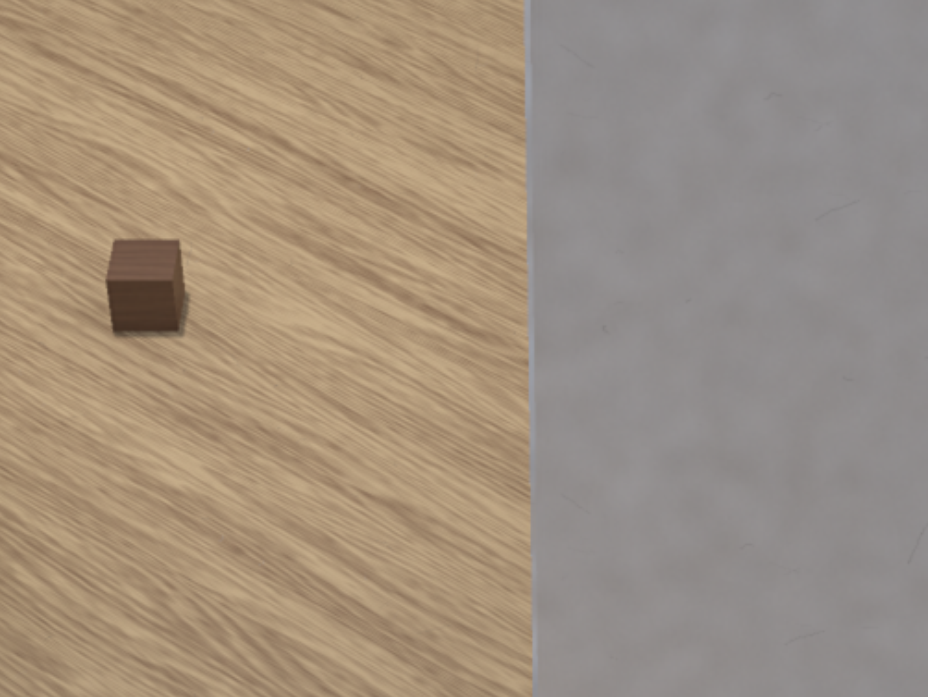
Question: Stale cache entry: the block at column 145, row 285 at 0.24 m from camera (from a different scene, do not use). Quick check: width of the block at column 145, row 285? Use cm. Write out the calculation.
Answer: Distance from the camera: about 142.3 cm
Edge pixels: (108, 285), (183, 285)
Span in pixels = 183 - 108 = 75 px
Focal length: about 2890 px
Actual span = distance from the camera * span in pixels / focal length = 142.3 * 75 / 2890 = 3.7 cm
